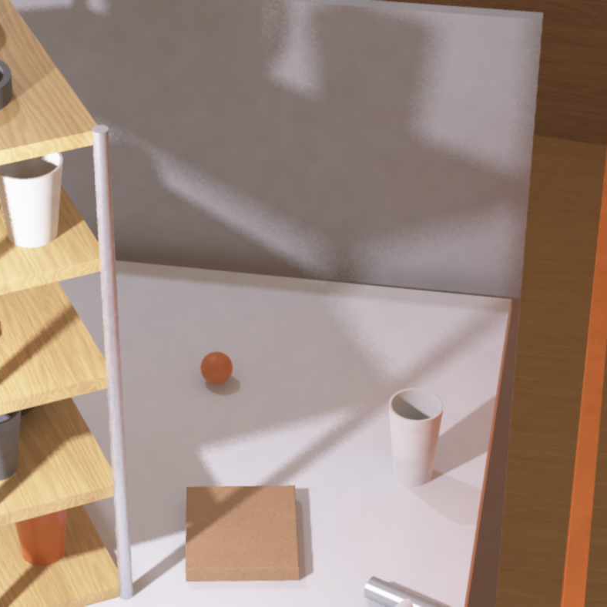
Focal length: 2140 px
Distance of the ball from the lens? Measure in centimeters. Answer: 281 cm.
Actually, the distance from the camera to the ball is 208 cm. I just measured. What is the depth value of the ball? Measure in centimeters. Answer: 208 cm.
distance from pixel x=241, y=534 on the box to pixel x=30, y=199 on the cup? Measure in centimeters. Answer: 42 cm.
